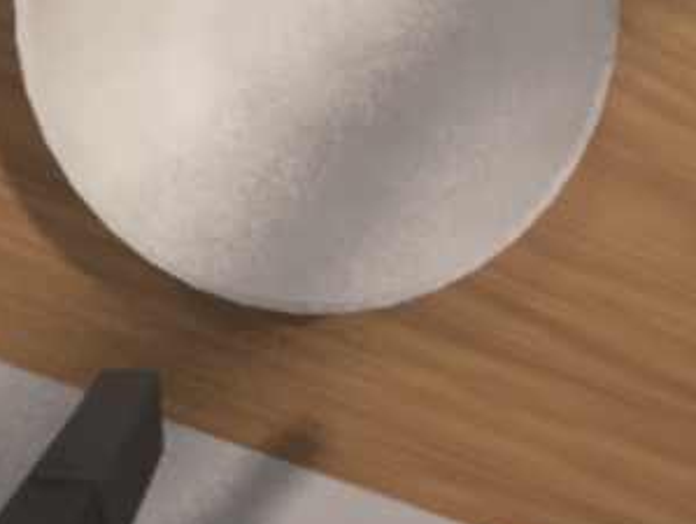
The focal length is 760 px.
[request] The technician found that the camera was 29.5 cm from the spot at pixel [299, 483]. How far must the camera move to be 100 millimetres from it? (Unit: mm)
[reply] 195
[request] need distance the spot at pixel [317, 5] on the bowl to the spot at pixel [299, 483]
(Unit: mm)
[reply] 173
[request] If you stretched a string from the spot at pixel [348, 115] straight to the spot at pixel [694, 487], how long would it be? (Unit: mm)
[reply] 207
